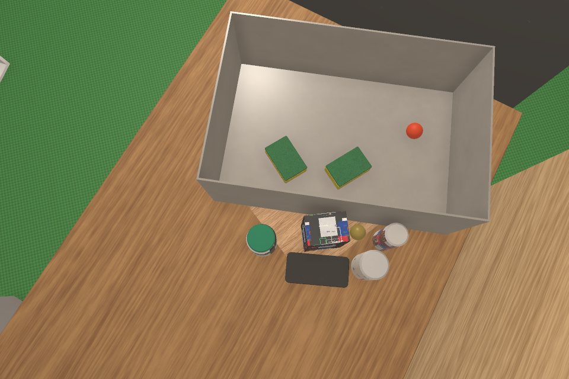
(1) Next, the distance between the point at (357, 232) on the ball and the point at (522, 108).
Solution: 62 inches
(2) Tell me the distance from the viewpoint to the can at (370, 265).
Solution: 35 inches
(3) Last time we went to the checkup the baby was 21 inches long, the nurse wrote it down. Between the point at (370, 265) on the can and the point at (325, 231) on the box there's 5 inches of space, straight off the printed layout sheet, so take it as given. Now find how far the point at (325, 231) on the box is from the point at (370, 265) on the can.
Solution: 5 inches
